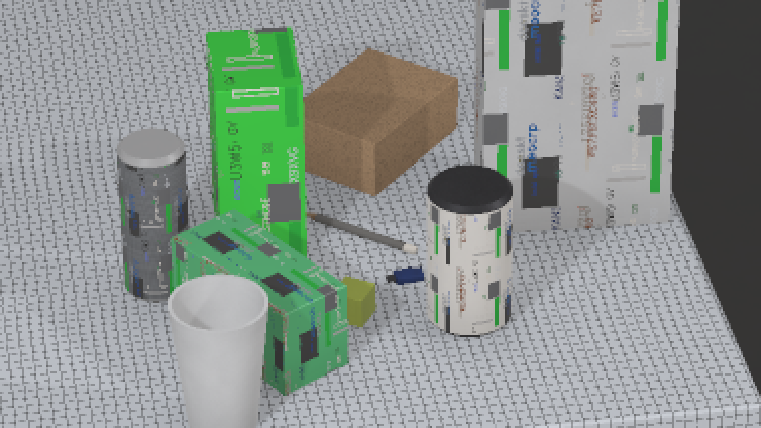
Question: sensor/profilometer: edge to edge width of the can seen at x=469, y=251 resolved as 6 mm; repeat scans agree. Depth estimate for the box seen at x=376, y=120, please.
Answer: 270 cm

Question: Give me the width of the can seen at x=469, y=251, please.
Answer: 6 mm can't be right. It looks like about 6 cm.

